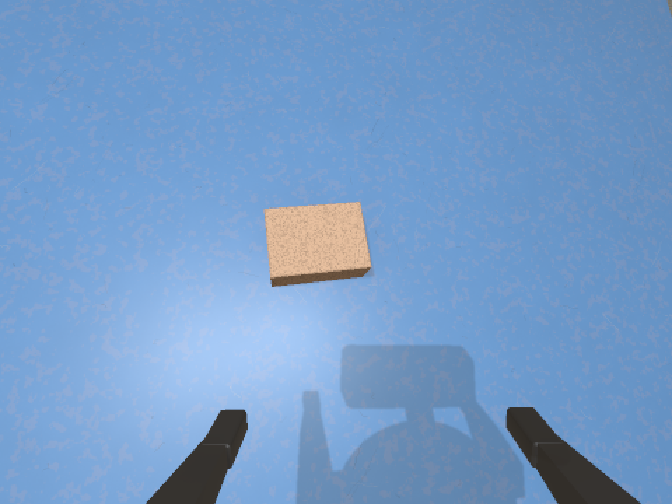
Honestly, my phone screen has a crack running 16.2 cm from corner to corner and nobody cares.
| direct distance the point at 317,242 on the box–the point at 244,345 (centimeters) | 8 |
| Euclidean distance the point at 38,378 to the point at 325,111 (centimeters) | 26.2 |
